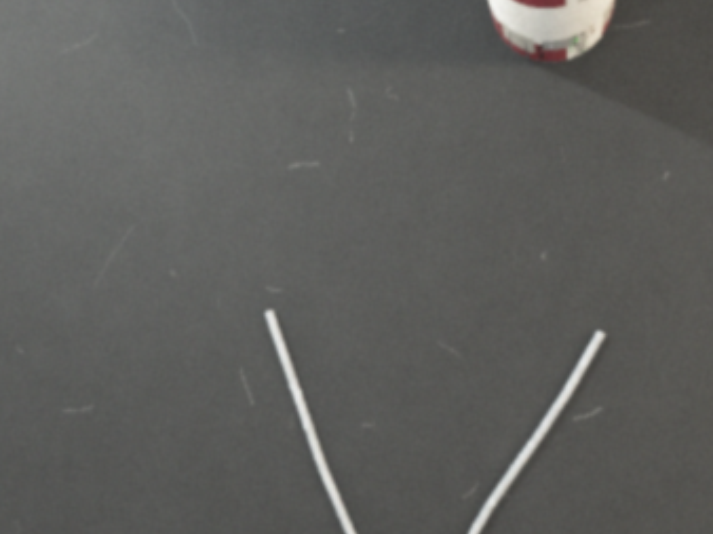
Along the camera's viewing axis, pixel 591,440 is 13.2 inches out.
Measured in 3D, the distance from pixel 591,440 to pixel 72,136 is 11 inches.
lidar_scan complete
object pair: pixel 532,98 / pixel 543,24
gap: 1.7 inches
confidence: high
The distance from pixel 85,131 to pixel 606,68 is 8.8 inches.
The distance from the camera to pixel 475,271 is 12.9 inches.
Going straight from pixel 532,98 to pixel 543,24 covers 1.7 inches.
